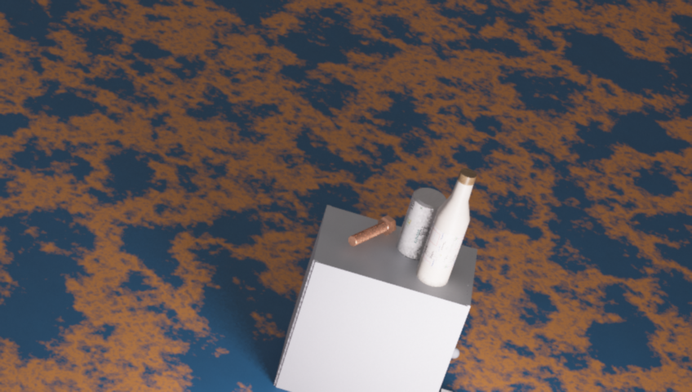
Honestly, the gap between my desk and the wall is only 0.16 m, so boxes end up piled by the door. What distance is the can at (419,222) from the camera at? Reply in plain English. Its depth is about 3.67 m.
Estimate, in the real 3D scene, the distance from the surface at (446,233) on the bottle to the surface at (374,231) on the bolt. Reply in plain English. About 0.17 m apart.
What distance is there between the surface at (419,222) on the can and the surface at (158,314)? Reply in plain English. It's about 0.56 m.
